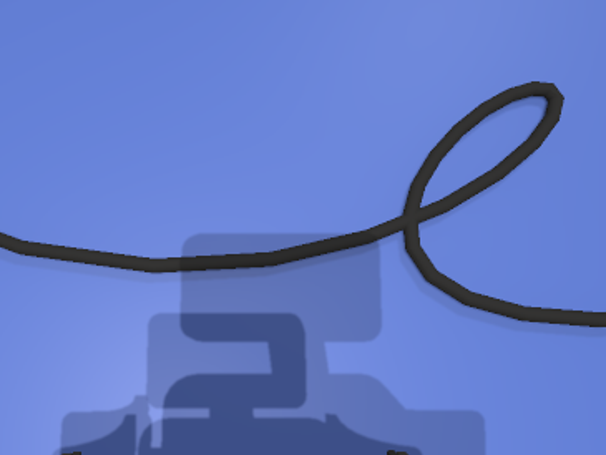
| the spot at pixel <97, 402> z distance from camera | 19 cm. |
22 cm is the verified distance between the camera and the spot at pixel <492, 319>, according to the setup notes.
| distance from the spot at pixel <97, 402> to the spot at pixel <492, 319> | 15.3 cm. |
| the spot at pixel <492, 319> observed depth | 22 cm. |
